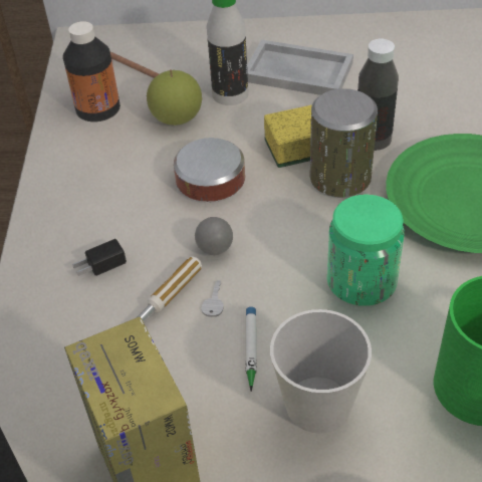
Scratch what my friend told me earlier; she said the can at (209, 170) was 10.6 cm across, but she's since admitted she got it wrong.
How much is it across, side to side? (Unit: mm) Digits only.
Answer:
83
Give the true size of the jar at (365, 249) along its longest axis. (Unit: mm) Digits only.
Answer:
114
